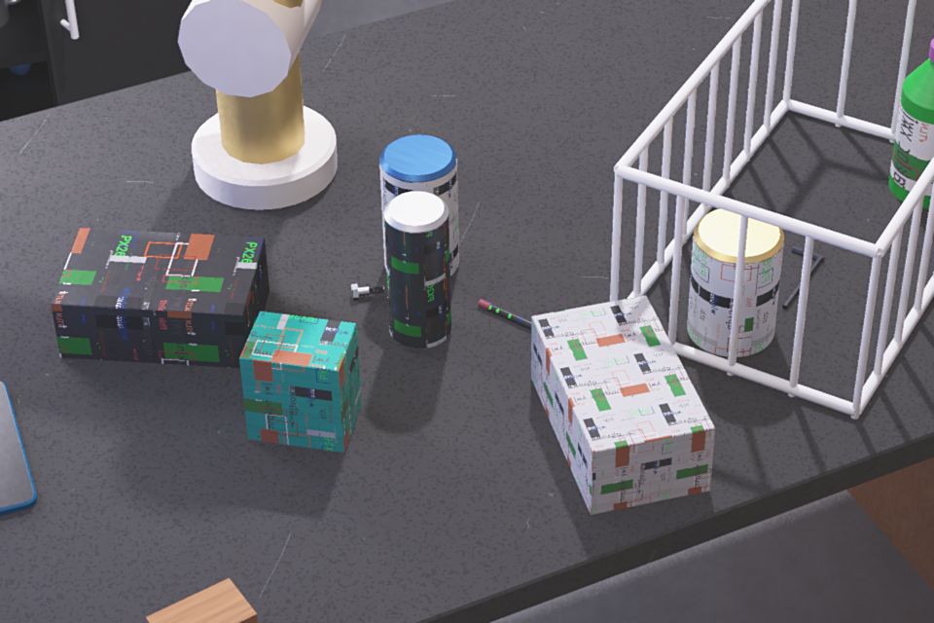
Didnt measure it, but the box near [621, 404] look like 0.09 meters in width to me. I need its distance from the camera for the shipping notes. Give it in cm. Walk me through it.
Actual span: about 11.7 cm
Opposite edges: (554, 432), (686, 375)
Span in pixels = sqrt((686 - 554)^2 + (432 - 375)^2) = 144 px
Focal length: about 2150 px
Depth = focal length * actual span / span in pixels = 2150 * 11.7 / 144 = 174.7 cm
